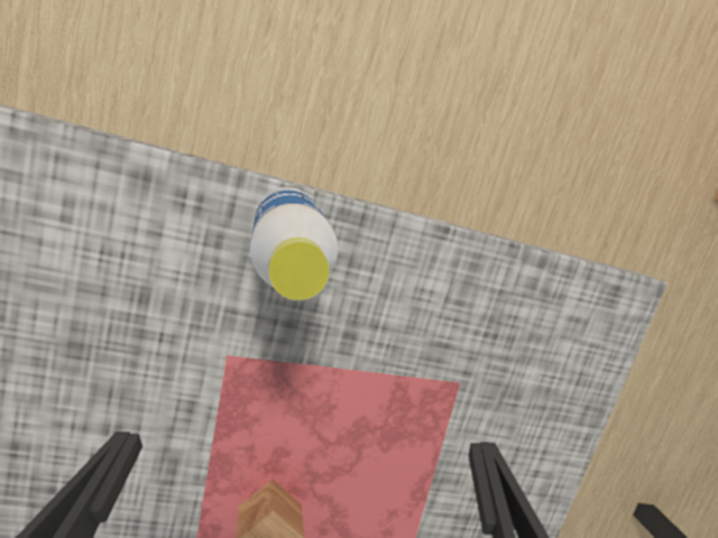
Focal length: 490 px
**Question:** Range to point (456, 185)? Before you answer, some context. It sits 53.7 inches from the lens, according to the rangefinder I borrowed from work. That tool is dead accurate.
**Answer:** 53.7 inches

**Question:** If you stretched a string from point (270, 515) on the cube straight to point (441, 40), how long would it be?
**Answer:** 46.9 inches

